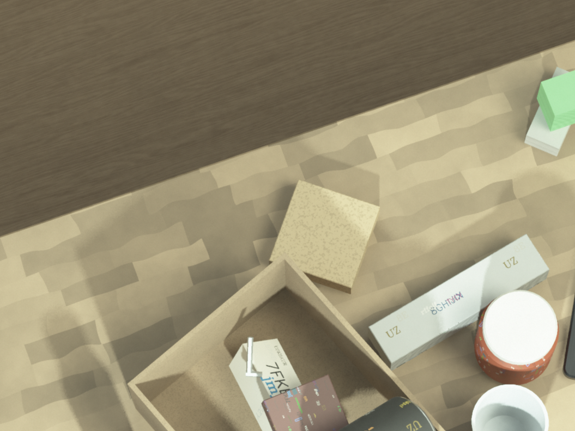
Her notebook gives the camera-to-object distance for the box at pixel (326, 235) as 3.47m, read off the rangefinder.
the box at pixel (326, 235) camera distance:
3.47m
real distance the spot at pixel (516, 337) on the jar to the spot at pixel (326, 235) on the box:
0.31m
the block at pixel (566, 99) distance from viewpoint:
3.45m
